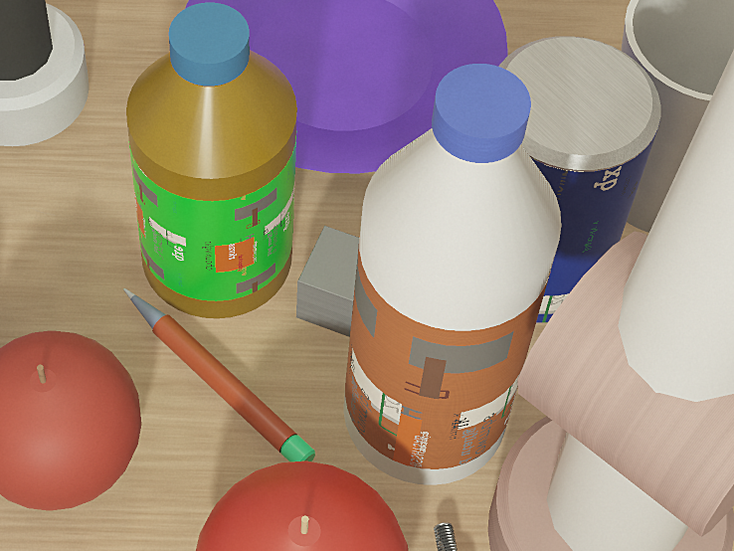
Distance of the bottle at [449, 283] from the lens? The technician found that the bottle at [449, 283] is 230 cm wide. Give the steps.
230 cm can't be right, so I'll go by the picture.
Actual span ≈ 6.7 cm
Edges: (358, 248), (542, 298)
Span in pixels = √((542 − 358)² + (298 − 248)²) = 191 px
Focal length ≈ 1600 px
Distance from the camera = focal length × actual span ÷ span in pixels = 1600 × 6.7 ÷ 191 = 56.1 cm
